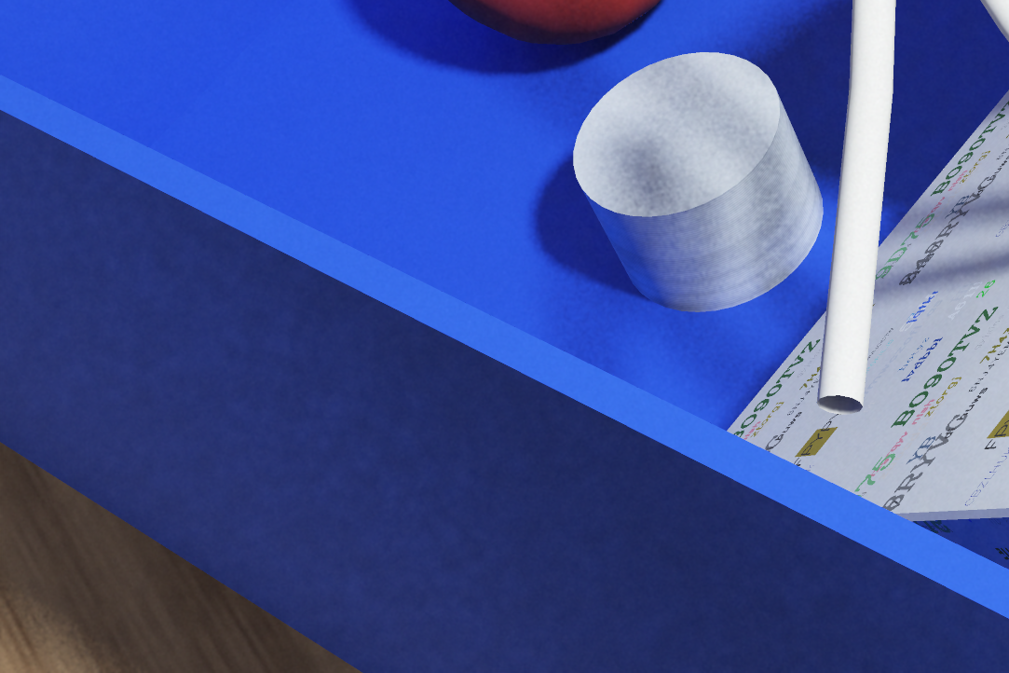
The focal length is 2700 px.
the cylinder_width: 1.6in
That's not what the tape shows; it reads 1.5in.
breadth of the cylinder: 1.5in
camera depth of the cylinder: 18.8in
